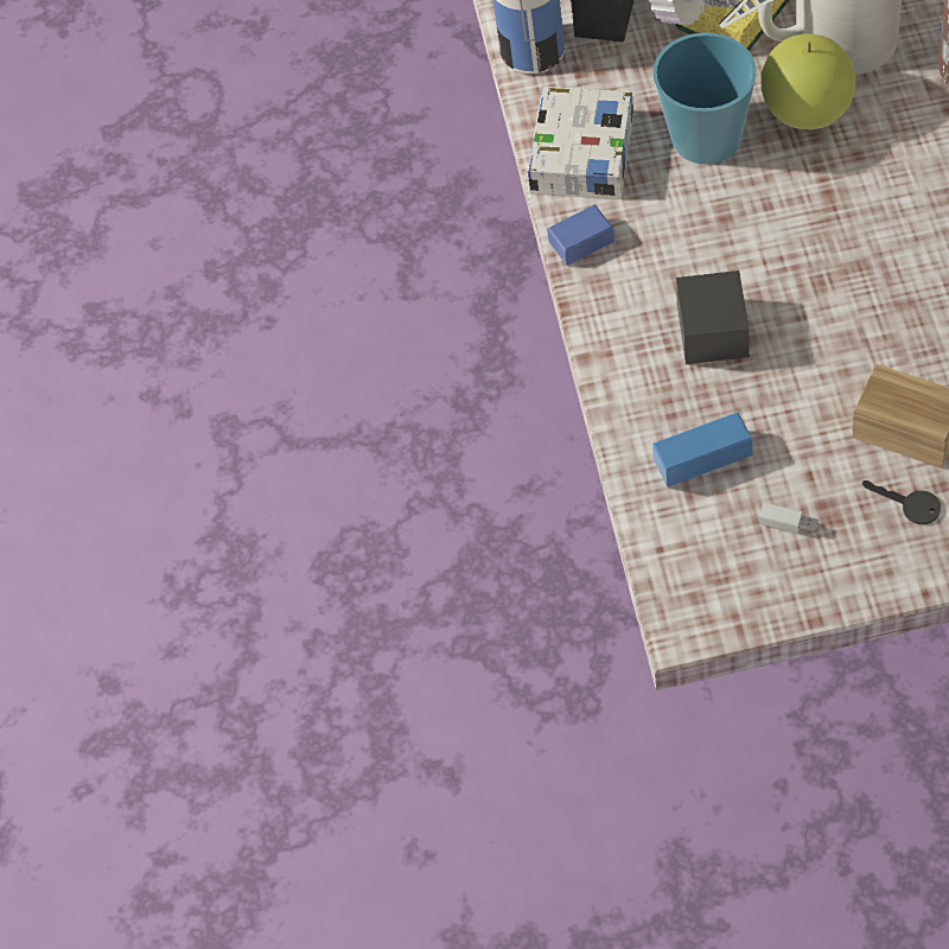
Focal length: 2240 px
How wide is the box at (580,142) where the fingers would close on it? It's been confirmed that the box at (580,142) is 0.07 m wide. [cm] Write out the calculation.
Real size: about 7.0 cm (from the question)
So the width is 7.0 cm.
